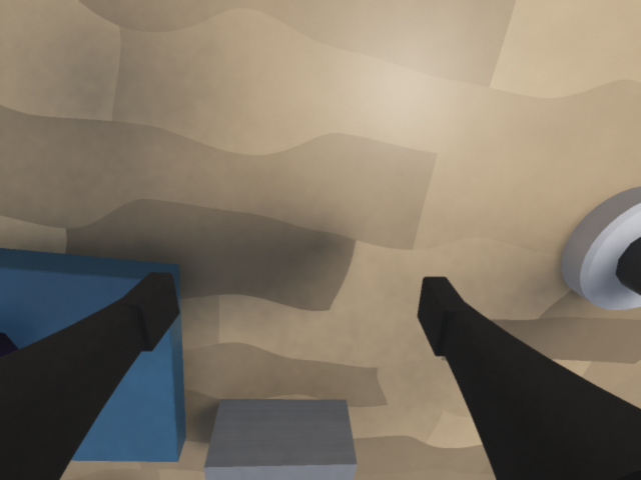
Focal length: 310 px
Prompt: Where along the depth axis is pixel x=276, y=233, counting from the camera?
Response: 20.4 centimetres

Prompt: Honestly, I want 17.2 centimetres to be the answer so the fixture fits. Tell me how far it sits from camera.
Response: 20.4 centimetres

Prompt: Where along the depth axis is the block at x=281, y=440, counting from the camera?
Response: 23.8 centimetres

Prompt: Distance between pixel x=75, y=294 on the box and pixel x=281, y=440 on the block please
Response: 17.6 centimetres

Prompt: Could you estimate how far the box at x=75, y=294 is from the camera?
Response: 18.7 centimetres

